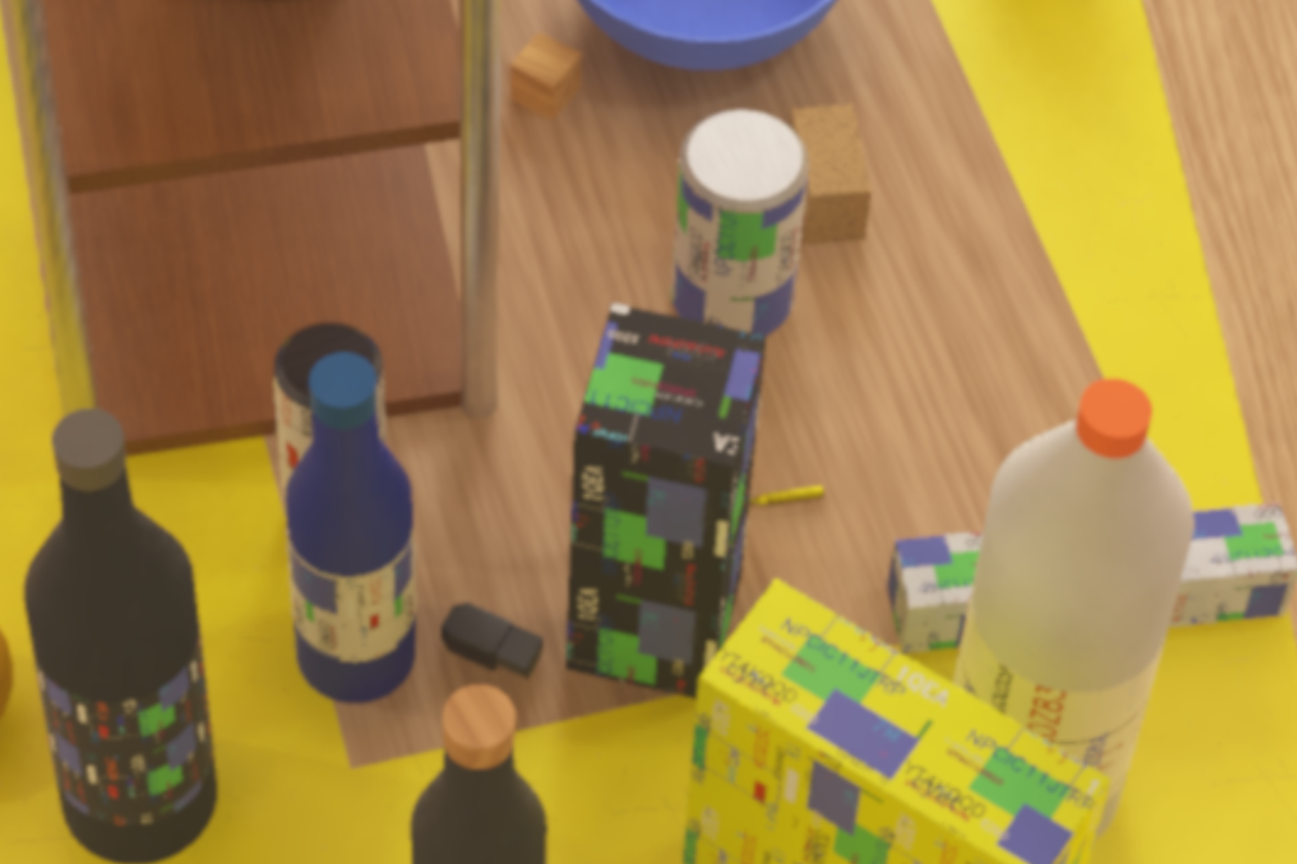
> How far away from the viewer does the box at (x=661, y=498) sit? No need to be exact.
about 1.6 m
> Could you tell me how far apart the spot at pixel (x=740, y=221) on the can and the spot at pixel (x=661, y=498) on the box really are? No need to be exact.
about 0.2 m
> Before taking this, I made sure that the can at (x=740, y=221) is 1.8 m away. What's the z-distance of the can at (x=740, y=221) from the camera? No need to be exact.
1.8 m
